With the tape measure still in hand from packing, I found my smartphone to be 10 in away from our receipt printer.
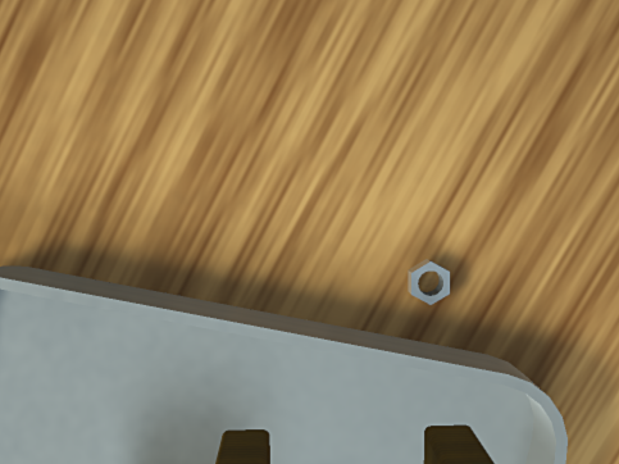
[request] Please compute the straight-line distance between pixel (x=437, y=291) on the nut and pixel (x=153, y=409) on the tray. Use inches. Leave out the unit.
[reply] 5.3
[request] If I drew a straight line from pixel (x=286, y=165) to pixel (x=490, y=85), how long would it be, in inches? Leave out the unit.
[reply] 3.6
